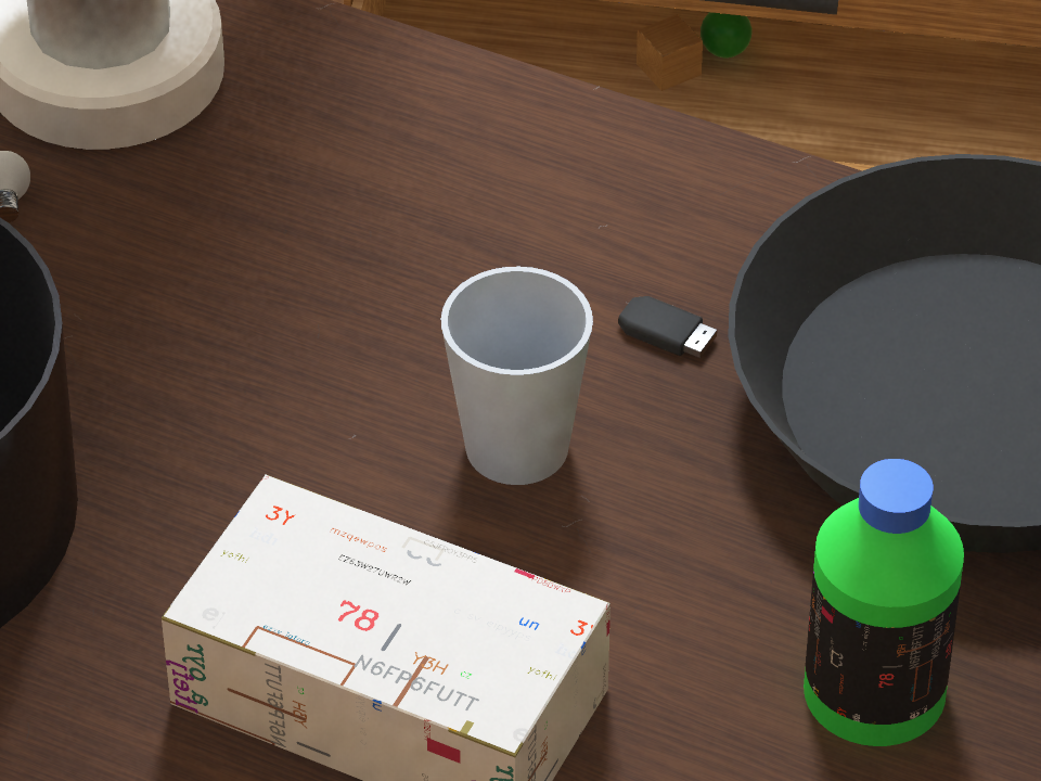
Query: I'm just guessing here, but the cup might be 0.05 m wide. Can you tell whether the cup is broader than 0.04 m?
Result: Yes
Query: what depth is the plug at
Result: 1.79 m
